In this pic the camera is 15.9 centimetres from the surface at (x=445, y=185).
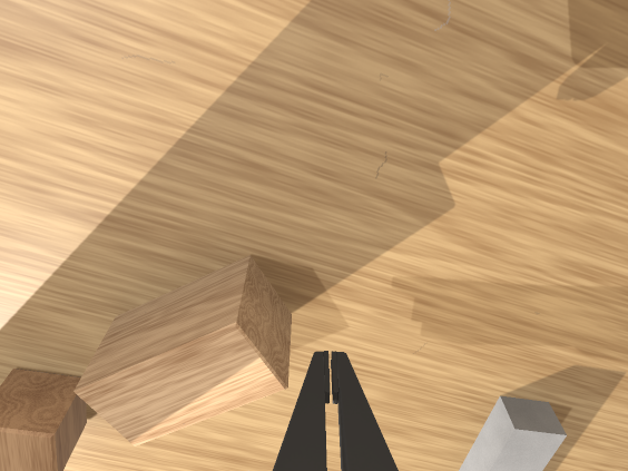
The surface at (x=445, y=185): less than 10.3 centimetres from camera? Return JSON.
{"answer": false}

